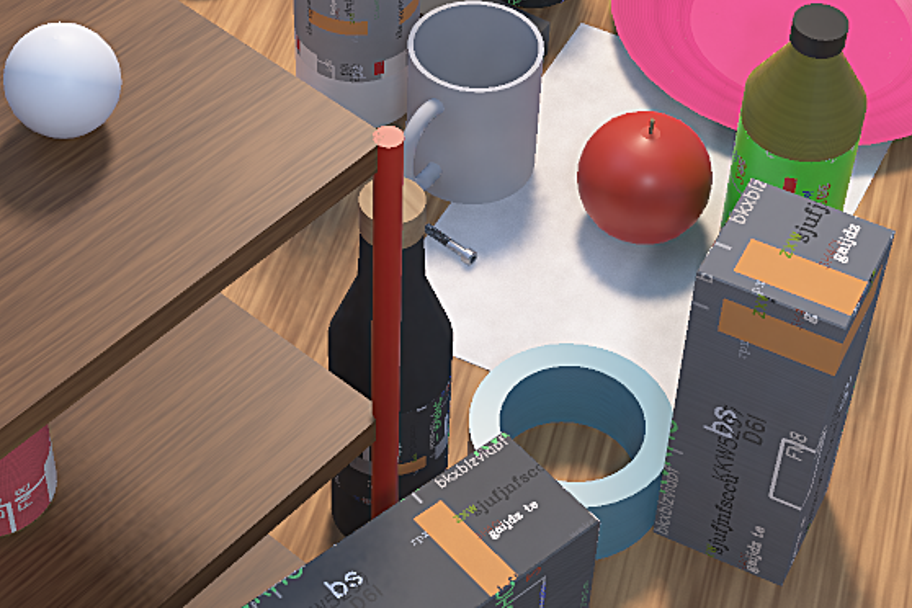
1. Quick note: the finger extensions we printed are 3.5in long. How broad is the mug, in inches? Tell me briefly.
About 3in across.
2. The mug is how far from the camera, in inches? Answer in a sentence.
I'd estimate 48.1in.
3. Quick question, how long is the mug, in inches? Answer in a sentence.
I'd say 4.7in.
